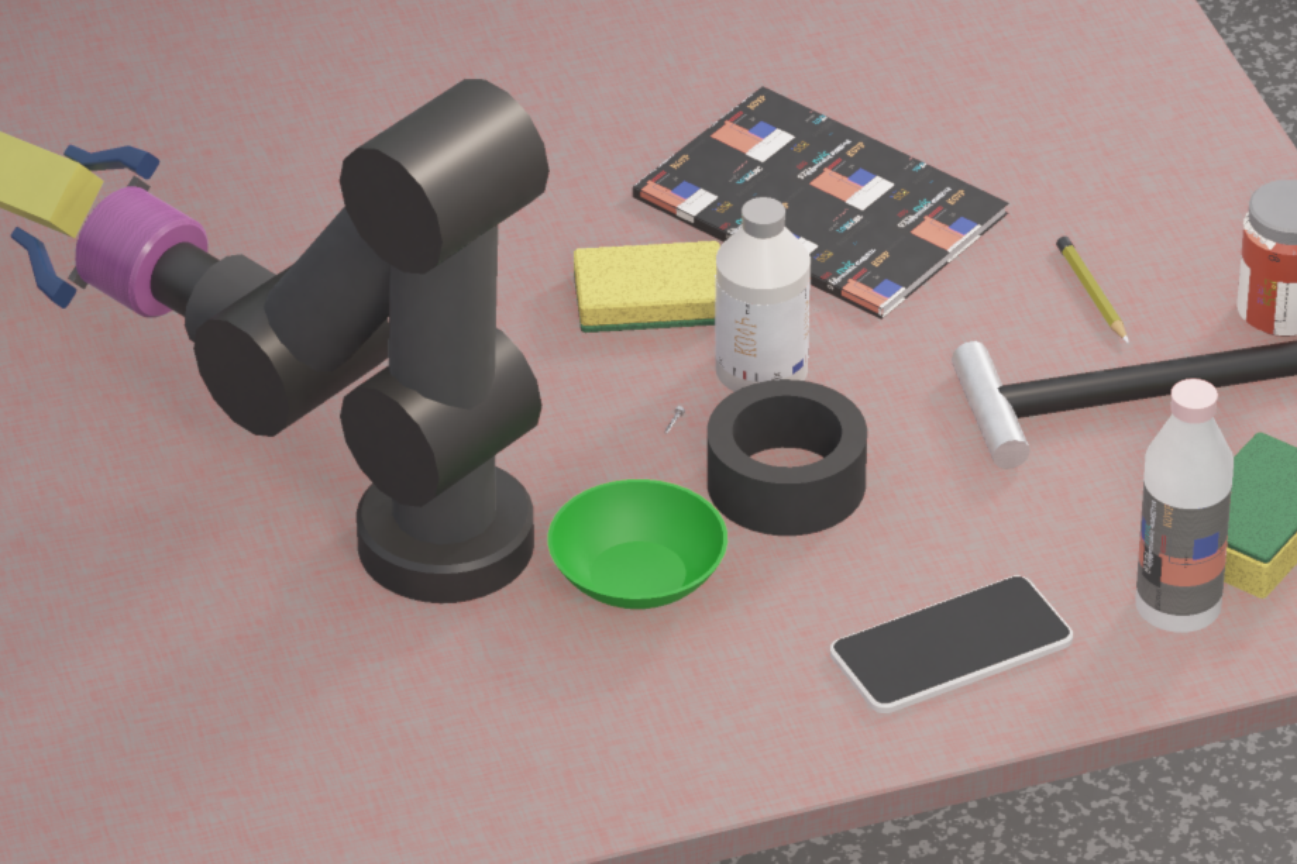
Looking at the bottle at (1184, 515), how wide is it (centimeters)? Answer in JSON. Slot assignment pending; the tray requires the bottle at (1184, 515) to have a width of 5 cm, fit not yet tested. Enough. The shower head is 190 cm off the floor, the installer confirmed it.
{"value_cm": 6}

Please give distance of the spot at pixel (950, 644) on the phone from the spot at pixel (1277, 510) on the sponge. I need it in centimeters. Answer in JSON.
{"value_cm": 25}

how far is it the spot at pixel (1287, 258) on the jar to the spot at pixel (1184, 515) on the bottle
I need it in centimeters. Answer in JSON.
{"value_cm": 32}

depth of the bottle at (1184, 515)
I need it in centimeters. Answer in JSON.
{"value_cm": 372}

